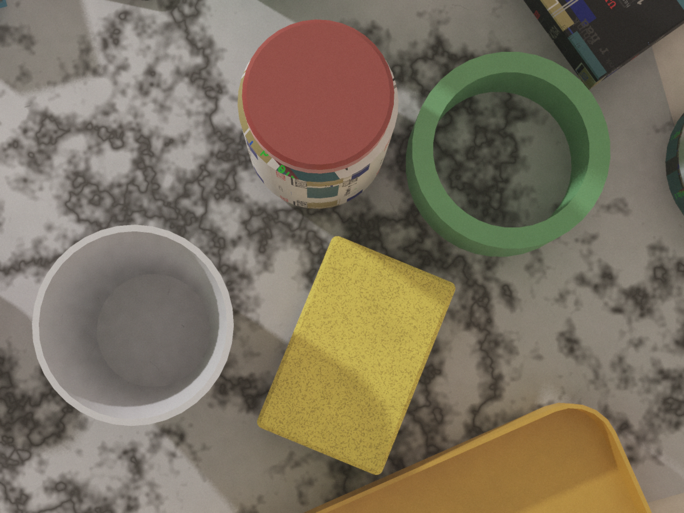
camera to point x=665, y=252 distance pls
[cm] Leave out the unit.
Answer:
72.9
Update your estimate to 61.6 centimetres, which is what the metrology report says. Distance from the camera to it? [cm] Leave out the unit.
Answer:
61.6
